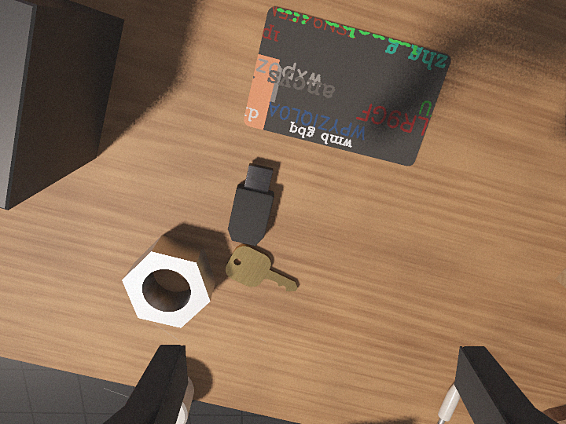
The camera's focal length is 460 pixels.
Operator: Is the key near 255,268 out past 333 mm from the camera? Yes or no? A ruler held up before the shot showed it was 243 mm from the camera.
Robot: No
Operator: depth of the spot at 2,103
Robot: It's 140 mm away.
